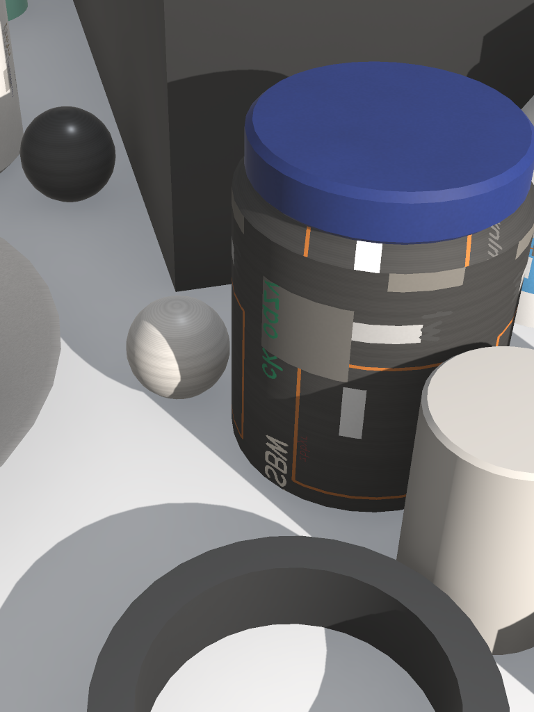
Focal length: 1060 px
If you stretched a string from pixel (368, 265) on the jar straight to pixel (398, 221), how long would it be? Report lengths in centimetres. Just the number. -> 1.4
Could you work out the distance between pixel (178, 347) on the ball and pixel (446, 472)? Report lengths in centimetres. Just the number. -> 11.5
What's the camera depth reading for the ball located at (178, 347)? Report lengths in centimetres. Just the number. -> 33.7
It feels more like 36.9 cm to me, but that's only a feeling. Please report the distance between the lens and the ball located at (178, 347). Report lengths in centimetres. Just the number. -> 33.7
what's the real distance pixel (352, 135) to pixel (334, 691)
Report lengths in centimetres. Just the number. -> 14.4
